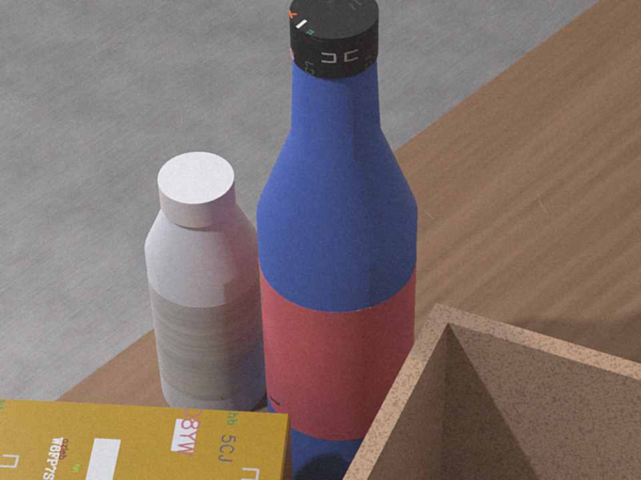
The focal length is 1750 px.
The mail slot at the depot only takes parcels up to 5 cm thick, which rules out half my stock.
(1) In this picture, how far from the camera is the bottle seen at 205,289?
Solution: approx. 69.7 cm
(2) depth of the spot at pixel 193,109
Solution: approx. 200 cm
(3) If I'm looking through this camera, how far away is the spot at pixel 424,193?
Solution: approx. 85.6 cm
